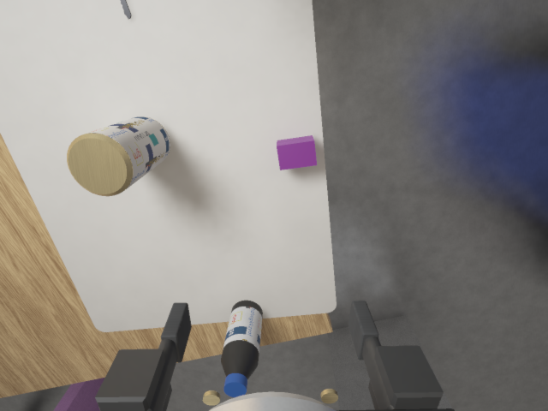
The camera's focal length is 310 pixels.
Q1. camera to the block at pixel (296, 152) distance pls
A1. About 389 millimetres.

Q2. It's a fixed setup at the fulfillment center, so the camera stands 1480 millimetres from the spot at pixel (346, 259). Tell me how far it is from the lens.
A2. 1480 millimetres.

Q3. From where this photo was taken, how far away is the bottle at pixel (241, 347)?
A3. About 440 millimetres.

